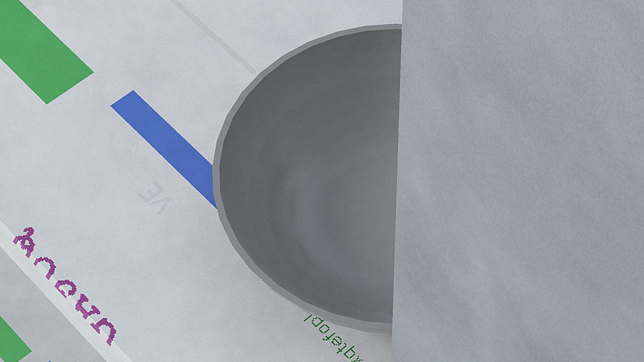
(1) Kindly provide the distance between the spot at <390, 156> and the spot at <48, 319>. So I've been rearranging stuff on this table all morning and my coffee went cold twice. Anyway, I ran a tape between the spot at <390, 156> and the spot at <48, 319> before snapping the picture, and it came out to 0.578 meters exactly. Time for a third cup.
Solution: It comes to 0.578 meters.
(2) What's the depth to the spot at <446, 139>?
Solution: That's 0.359 meters.
